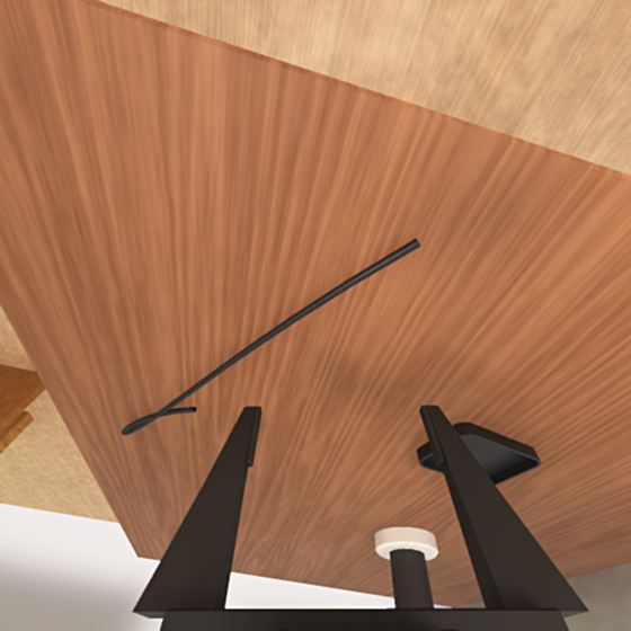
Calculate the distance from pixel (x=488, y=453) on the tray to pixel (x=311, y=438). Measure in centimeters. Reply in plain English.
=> From pixel (x=488, y=453) on the tray to pixel (x=311, y=438) it is 16.9 cm.
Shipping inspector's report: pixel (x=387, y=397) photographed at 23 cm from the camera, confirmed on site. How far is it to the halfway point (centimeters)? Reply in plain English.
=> It works out to 11.5 cm.
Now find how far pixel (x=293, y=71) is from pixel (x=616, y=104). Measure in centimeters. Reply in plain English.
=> The distance from pixel (x=616, y=104) to pixel (x=293, y=71) is 116.3 cm.
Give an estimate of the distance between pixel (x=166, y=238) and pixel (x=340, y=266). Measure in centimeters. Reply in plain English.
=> The 3D distance between pixel (x=166, y=238) and pixel (x=340, y=266) comes to 10 cm.
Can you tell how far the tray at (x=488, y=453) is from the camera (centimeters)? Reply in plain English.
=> Along the camera's viewing axis, the tray at (x=488, y=453) is 26.4 cm out.
